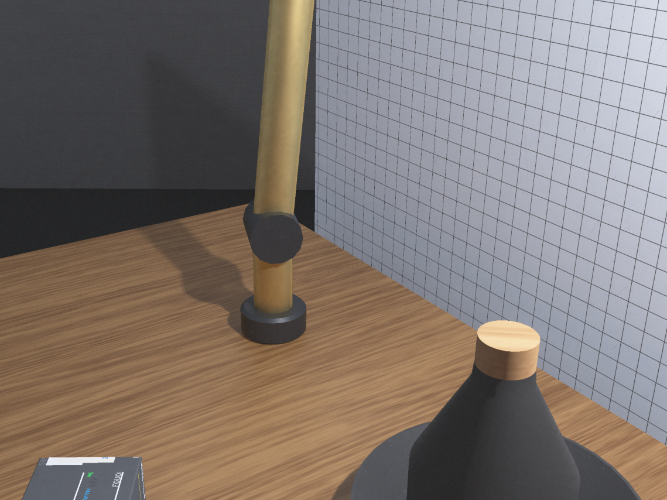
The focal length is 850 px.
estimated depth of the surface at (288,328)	100 cm
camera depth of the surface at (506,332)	41 cm
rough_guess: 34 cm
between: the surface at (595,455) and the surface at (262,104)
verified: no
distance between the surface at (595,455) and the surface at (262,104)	49 cm
